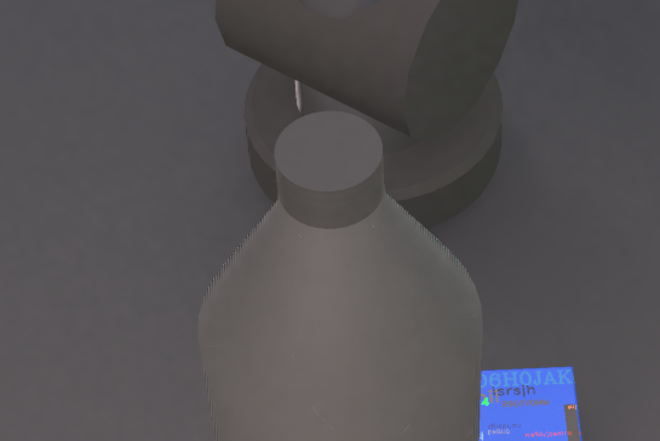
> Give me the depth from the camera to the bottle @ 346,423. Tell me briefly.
0.52 metres.
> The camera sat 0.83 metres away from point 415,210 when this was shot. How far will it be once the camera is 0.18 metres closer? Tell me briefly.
That comes to 0.65 metres.
